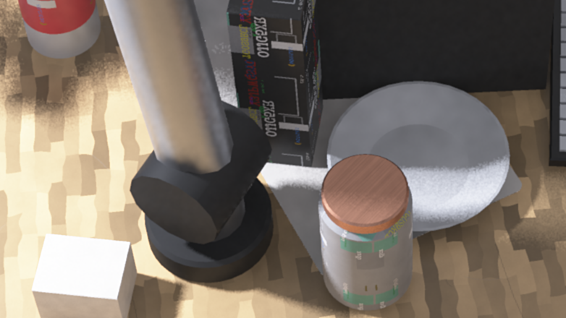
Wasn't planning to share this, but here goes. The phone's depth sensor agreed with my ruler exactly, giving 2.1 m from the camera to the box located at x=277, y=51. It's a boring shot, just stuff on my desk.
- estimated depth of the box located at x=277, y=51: 2.1 m.
